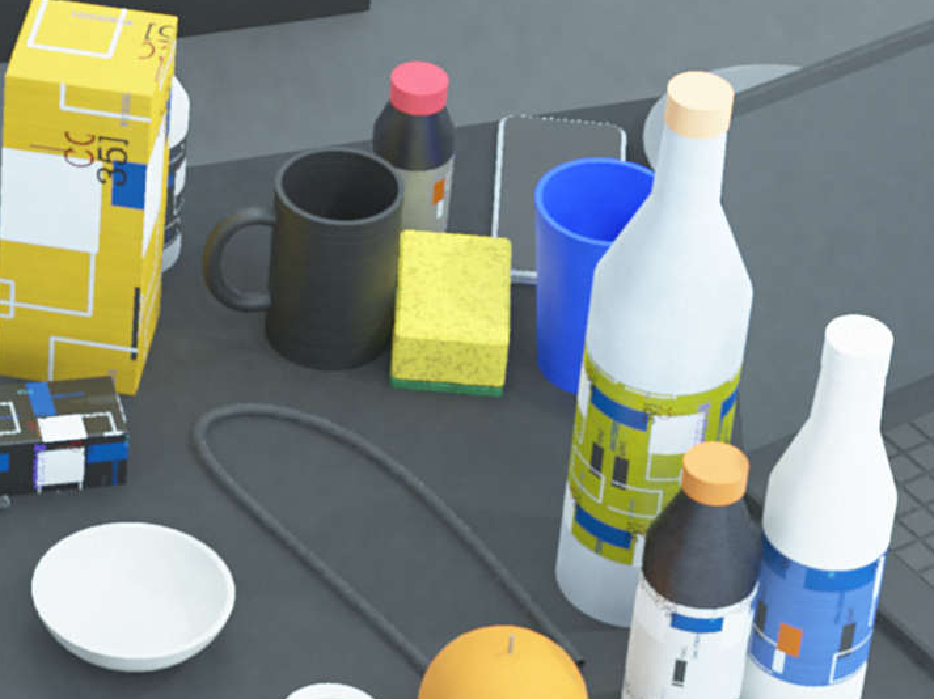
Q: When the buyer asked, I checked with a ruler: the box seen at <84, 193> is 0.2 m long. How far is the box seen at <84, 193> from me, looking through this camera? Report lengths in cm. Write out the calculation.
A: Real size = 20.0 cm (as stated)
Edge pixels: (71, 379), (93, 5)
Size in the image = sqrt((93 - 71)**2 + (379 - 5)**2) = 375 px
Focal length ~ 4720 px
Depth = focal length * real size / size in the image = 4720 * 20.0 / 375 = 251.7 cm
